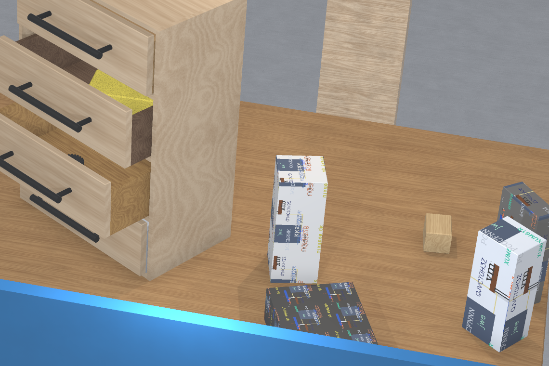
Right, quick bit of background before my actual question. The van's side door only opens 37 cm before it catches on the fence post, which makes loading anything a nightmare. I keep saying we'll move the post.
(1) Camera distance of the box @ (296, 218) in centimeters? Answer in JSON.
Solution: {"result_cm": 252}
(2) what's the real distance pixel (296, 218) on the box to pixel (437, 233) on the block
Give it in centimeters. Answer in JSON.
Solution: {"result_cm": 27}
